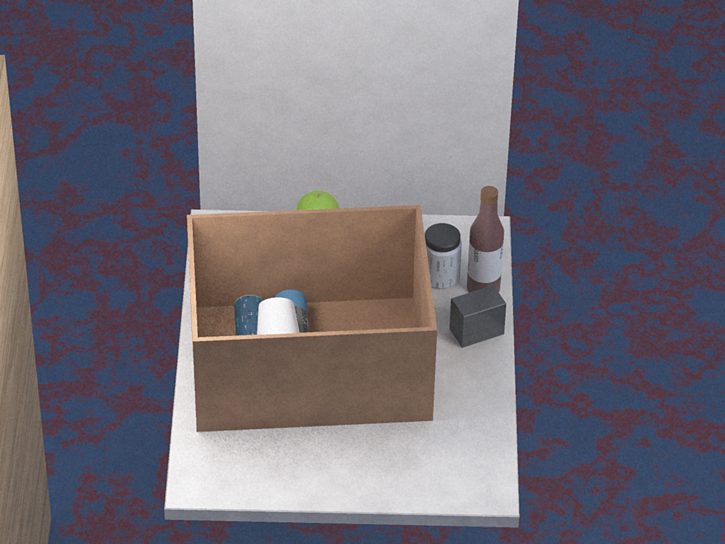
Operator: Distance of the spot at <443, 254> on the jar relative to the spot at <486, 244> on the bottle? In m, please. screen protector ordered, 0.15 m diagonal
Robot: approx. 0.09 m
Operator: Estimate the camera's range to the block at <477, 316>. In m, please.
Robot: approx. 4.75 m
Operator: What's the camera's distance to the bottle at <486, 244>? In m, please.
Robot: approx. 4.78 m
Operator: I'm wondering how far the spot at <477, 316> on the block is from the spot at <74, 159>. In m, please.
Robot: approx. 1.94 m
